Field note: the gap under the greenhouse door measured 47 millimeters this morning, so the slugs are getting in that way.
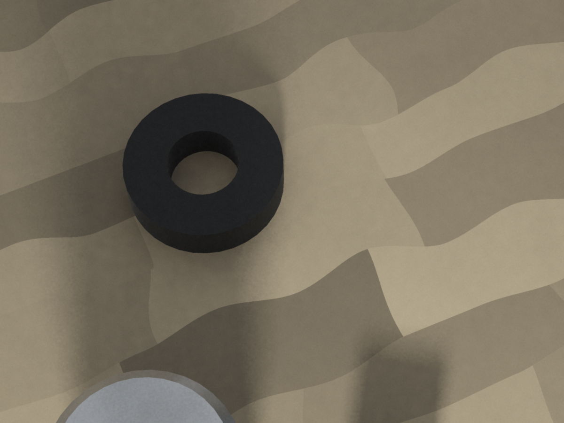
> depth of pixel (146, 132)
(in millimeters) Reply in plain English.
Around 599 millimeters.
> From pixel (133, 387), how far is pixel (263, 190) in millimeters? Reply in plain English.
That's roughly 166 millimeters.
